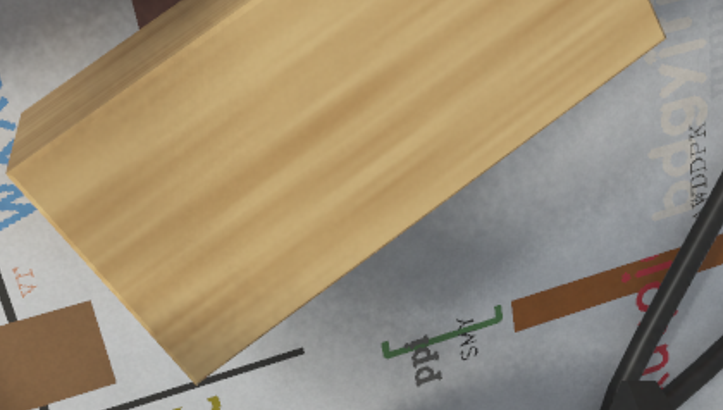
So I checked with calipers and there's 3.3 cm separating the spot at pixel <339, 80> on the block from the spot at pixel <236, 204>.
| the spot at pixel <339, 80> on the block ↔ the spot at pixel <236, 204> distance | 3.3 cm |
